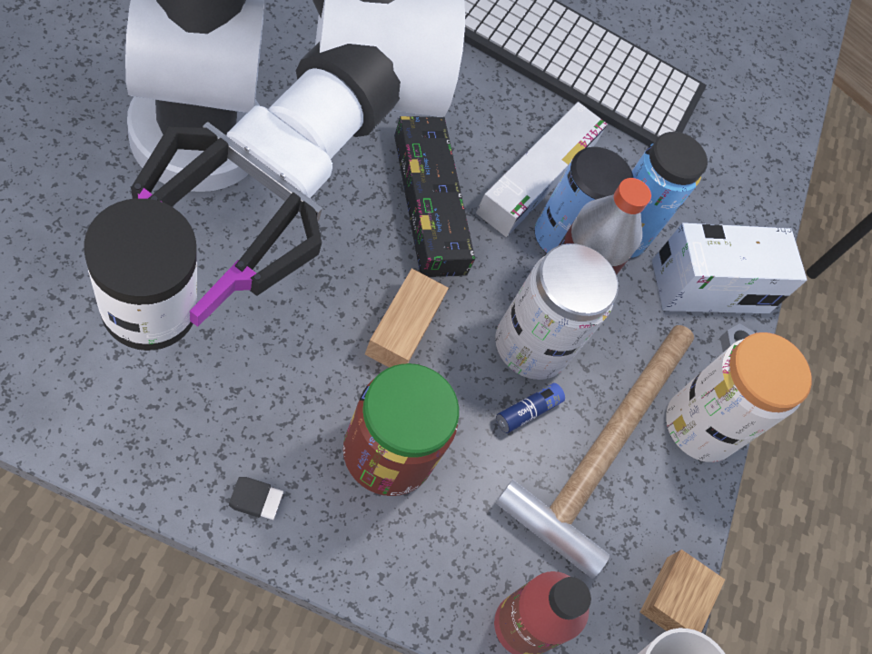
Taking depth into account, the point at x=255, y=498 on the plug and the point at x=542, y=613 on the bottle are 263 mm apart.
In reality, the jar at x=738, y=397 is 78 mm wide.
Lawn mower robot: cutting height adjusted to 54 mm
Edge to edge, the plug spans 41 mm.
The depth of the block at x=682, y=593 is 845 mm.
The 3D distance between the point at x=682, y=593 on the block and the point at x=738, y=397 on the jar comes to 182 mm.
